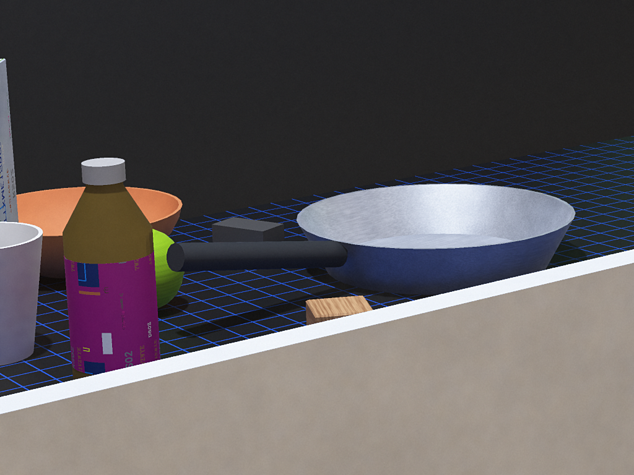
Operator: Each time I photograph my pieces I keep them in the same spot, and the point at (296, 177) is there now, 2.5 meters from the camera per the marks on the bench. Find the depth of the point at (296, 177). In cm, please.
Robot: 250 cm
